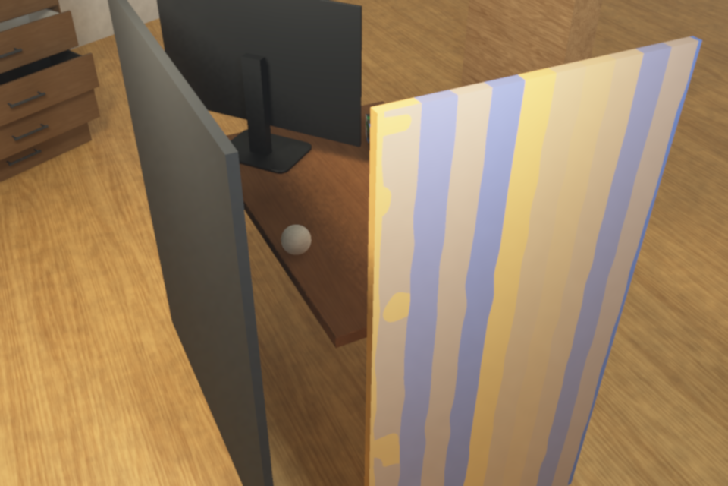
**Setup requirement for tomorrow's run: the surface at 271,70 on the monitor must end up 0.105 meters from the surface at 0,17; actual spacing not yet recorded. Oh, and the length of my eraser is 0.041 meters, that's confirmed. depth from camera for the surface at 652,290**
2.519 meters

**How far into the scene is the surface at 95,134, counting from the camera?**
3.367 meters

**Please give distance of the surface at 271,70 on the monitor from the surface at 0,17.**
1.525 meters

